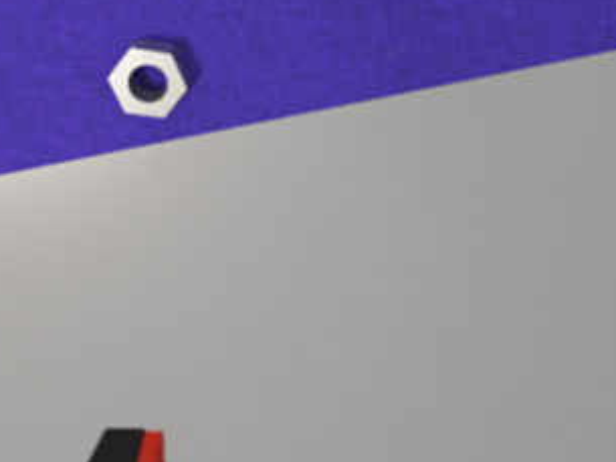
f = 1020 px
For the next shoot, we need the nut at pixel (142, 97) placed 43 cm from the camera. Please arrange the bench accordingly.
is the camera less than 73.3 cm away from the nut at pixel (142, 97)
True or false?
True
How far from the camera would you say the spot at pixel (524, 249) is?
66 cm
